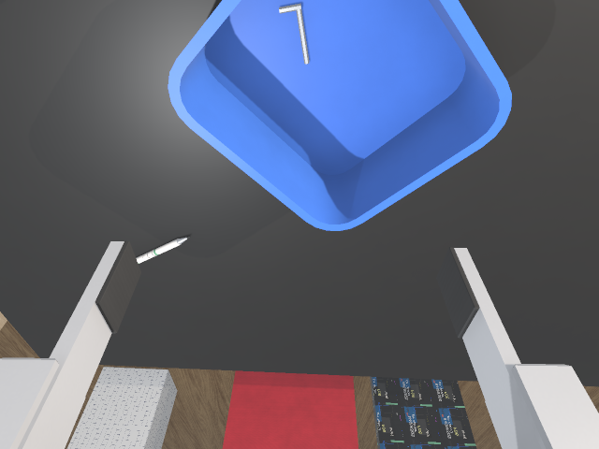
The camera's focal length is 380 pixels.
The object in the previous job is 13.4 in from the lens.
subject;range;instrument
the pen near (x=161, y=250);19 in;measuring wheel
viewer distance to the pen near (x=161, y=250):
19 in
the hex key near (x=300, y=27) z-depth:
12 in
